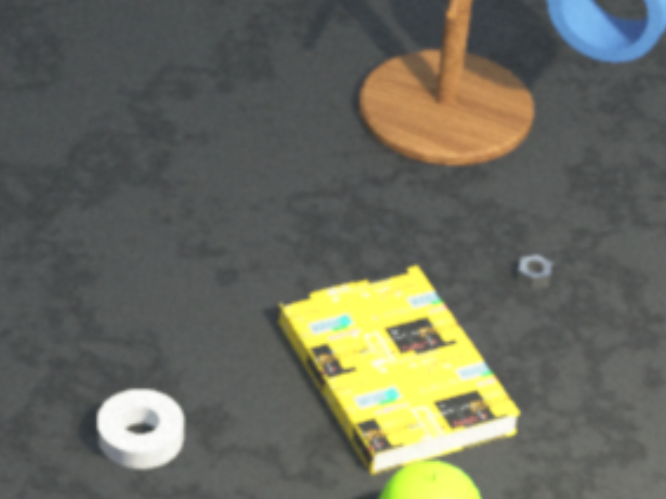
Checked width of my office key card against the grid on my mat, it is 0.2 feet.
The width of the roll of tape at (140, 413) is 0.2 feet.
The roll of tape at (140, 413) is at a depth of 5.5 feet.
